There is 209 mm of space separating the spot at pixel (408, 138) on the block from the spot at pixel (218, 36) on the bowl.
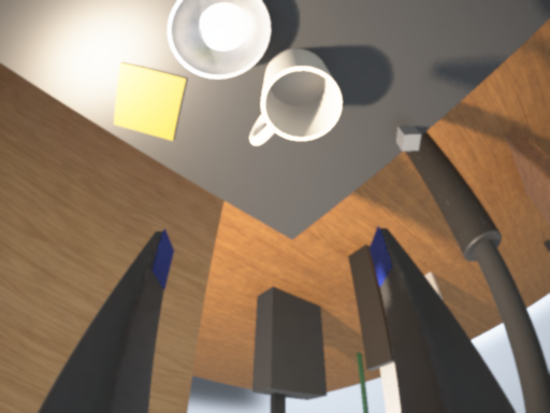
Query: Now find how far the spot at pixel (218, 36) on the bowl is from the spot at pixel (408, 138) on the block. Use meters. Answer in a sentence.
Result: Going straight from the spot at pixel (408, 138) on the block to the spot at pixel (218, 36) on the bowl covers 0.209m.
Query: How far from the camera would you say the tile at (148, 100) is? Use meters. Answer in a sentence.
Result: The distance between the lens and the tile at (148, 100) is 0.26m.
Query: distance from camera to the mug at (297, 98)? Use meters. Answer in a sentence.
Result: Relative to the camera, the mug at (297, 98) sits at a depth of 0.26m.
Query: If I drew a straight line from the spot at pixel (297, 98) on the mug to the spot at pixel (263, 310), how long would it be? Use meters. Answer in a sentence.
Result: Taking depth into account, the spot at pixel (297, 98) on the mug and the spot at pixel (263, 310) are 1.625m apart.
